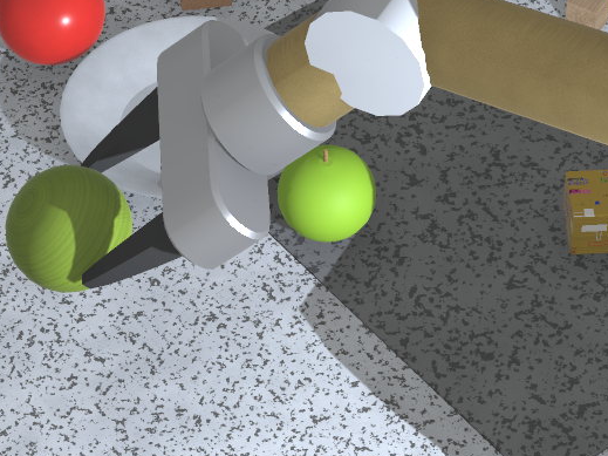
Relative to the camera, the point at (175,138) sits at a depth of 1.5 metres.
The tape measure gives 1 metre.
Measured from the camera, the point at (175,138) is 1 metre away.
